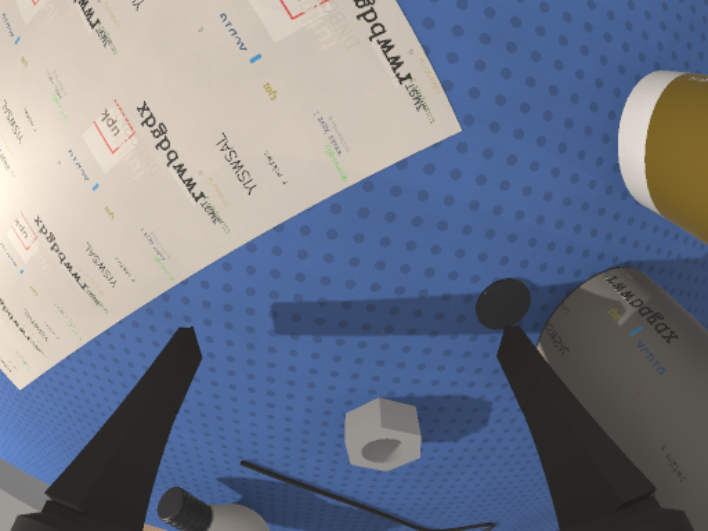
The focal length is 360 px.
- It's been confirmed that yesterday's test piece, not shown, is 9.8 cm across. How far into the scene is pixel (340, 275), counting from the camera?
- 12.3 cm.
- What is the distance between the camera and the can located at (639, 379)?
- 7.9 cm.
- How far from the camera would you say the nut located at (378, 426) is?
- 13.7 cm.
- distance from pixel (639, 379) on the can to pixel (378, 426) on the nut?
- 9.9 cm.
